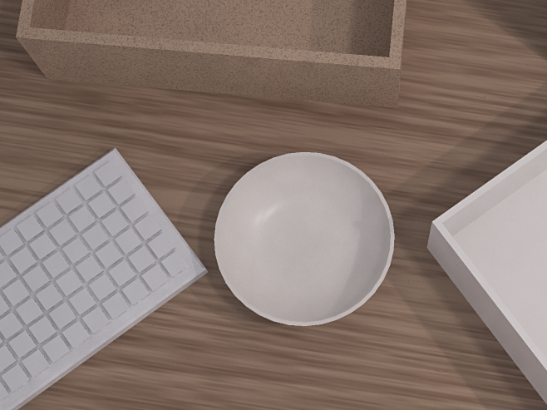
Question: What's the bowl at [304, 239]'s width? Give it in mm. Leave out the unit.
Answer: 142

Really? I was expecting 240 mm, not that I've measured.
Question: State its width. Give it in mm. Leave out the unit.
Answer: 142

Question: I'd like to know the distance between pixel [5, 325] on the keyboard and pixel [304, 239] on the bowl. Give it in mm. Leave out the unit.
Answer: 247

